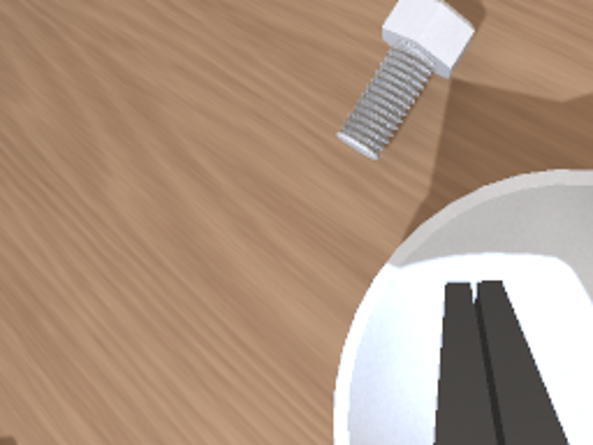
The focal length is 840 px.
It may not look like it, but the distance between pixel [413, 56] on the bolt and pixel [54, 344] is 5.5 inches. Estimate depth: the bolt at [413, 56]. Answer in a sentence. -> The camera is separated from the bolt at [413, 56] by 8.4 inches.
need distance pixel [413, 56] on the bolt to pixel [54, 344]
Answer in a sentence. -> From pixel [413, 56] on the bolt to pixel [54, 344] it is 5.5 inches.
